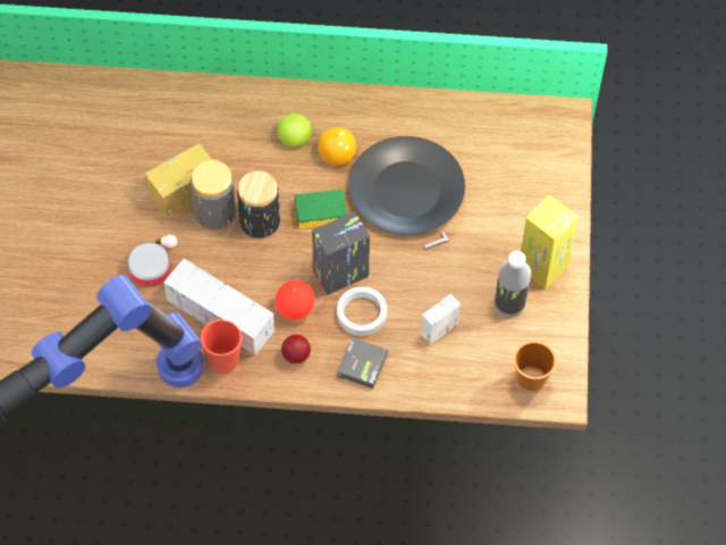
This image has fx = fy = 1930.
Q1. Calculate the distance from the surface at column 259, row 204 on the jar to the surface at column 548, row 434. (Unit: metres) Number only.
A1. 1.09

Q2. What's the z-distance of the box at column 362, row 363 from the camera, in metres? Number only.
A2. 3.7

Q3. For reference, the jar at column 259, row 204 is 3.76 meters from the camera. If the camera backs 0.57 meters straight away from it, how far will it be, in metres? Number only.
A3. 4.33

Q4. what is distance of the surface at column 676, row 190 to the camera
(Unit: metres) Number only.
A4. 4.82

